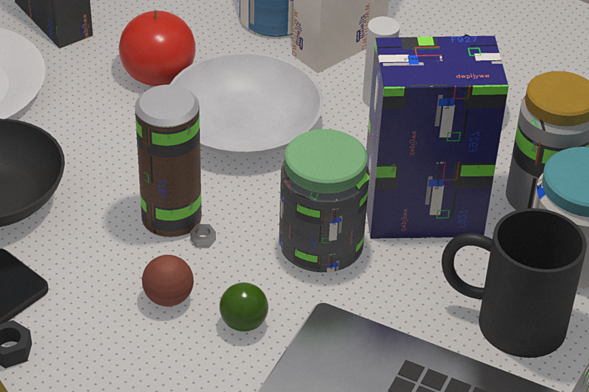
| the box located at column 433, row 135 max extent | 7 inches |
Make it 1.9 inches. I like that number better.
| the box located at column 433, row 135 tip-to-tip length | 7 inches |
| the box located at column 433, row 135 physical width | 4.4 inches |
